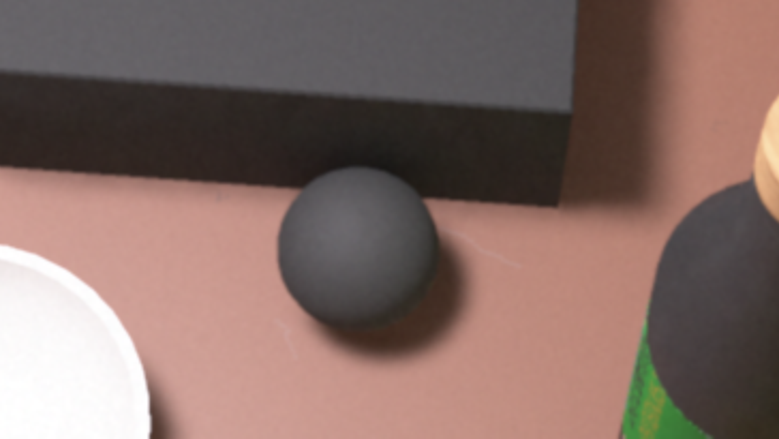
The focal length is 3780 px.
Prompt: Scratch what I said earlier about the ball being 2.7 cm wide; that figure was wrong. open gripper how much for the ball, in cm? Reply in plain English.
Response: That'd be about 4.2 centimeters.

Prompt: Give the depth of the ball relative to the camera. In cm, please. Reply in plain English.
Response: Roughly 96.7 centimeters.

